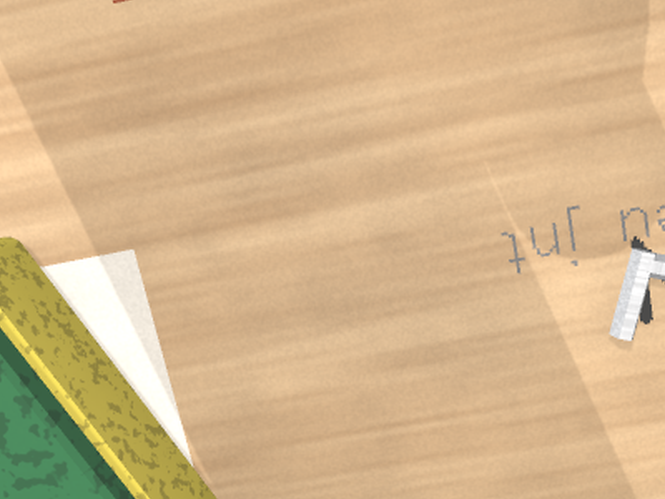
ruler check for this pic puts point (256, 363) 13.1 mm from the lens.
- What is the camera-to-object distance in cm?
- Roughly 13.1 cm. The 13.1 mm figure must have the wrong number or unit.
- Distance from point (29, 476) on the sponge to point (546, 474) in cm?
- approximately 10 cm
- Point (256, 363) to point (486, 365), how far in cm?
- approximately 4.8 cm
